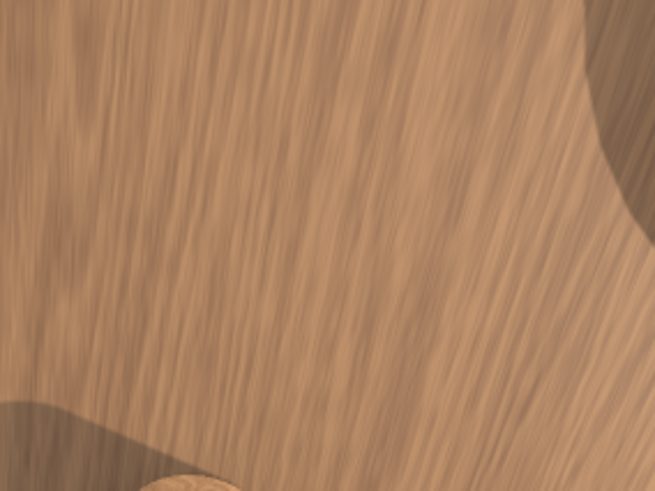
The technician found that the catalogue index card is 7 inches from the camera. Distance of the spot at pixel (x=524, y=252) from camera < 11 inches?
Yes

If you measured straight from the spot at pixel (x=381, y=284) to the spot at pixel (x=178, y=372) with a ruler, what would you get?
2 inches

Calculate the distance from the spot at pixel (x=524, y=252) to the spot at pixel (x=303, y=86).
2 inches

